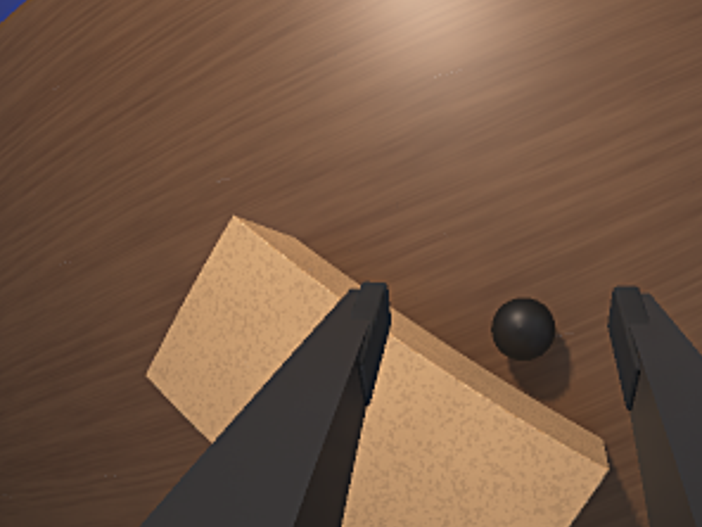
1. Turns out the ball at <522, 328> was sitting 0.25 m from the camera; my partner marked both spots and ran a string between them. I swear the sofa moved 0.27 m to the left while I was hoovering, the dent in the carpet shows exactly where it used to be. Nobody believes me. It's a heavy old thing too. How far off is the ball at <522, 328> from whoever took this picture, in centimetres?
25
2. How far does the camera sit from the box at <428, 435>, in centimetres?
22.7
